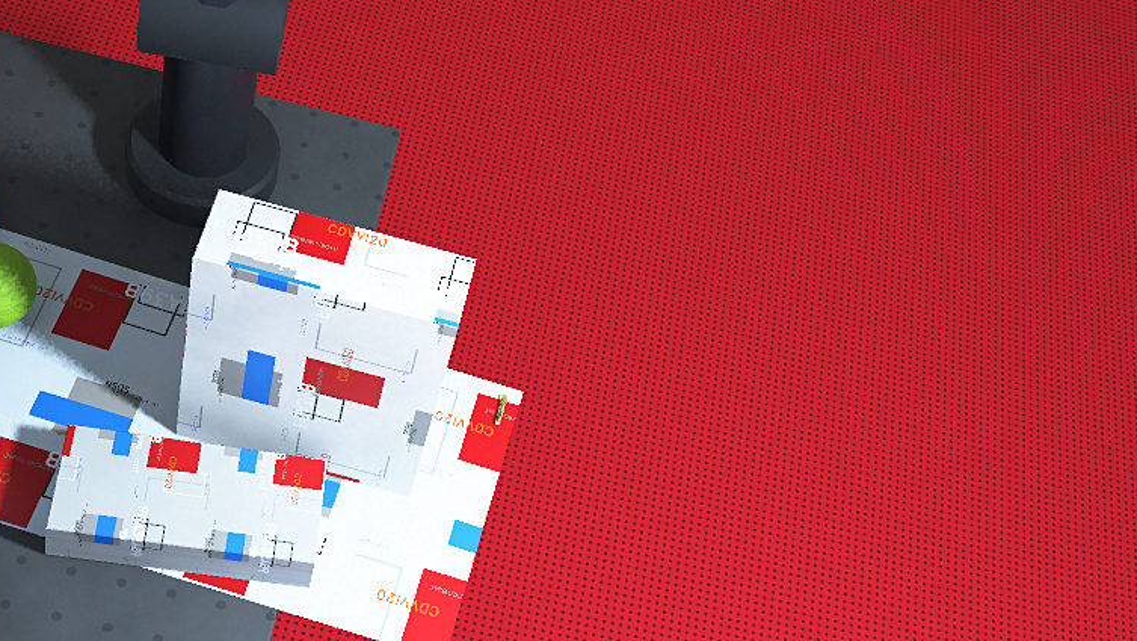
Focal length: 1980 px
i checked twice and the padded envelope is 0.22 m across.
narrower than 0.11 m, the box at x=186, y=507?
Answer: yep
